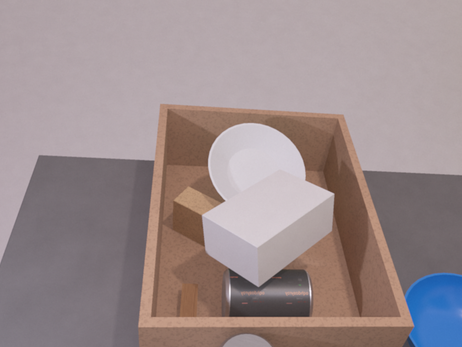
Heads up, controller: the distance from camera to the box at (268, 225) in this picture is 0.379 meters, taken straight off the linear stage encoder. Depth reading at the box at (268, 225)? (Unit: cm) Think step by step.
Depth ≈ 37.9 cm (from the question)
Answer: 37.9 cm
